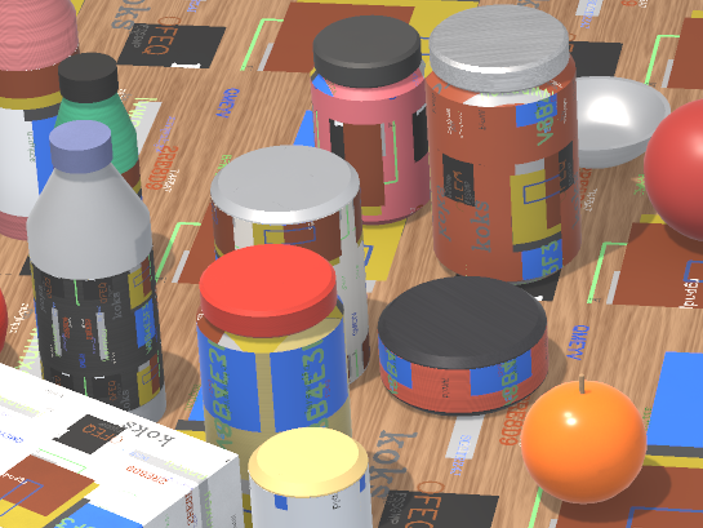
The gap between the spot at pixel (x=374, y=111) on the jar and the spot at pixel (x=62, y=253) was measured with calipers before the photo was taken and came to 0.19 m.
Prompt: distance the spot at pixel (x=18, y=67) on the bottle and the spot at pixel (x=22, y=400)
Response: Straight line: 0.2 m.

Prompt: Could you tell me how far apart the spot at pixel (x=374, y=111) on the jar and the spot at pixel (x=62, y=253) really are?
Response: Straight line: 0.19 m.

